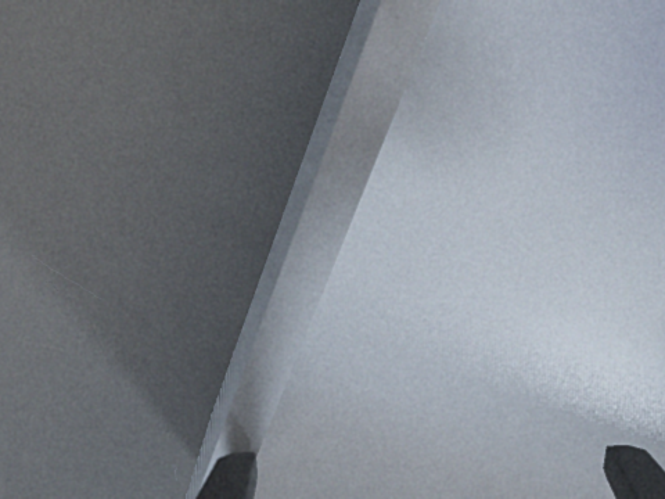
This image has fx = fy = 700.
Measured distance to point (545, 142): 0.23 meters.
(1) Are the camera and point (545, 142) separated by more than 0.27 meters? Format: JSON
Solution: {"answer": false}
